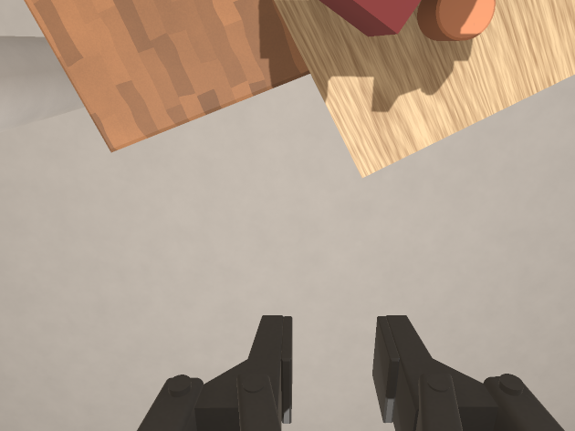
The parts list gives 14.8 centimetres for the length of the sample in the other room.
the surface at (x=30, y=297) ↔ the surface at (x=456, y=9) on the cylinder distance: 114.2 centimetres
